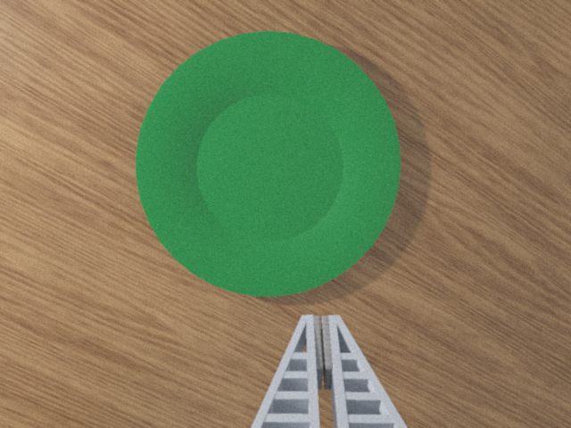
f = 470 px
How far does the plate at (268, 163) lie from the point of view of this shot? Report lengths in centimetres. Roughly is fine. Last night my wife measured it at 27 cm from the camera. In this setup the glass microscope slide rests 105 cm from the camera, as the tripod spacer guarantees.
27 cm

